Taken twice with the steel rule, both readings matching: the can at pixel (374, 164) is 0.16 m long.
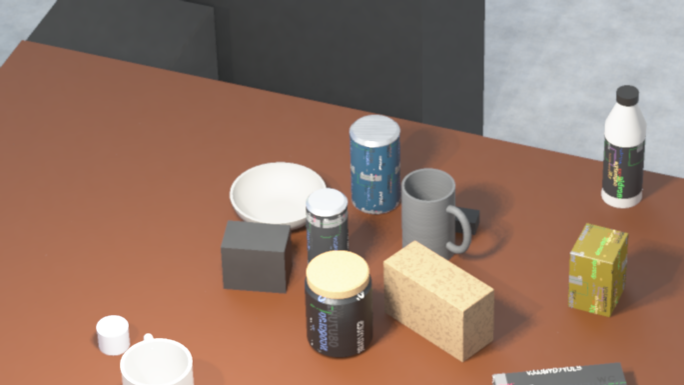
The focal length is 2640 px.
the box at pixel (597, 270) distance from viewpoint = 4.01 m
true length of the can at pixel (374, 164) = 0.16 m
